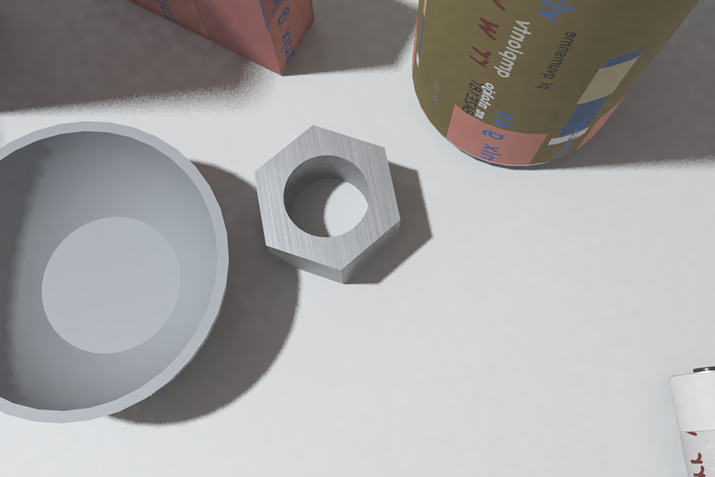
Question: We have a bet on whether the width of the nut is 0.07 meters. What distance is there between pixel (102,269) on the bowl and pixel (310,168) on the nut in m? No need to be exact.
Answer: Approx. 0.07 meters

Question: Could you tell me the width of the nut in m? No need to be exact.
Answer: Approx. 0.04 meters

